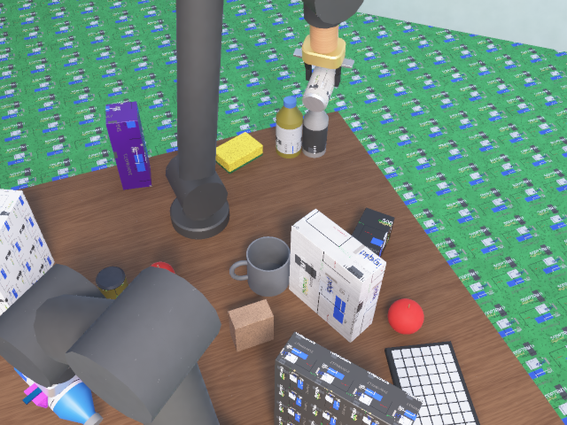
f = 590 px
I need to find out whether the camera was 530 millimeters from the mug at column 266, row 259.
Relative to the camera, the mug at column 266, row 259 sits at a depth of 1261 millimeters.
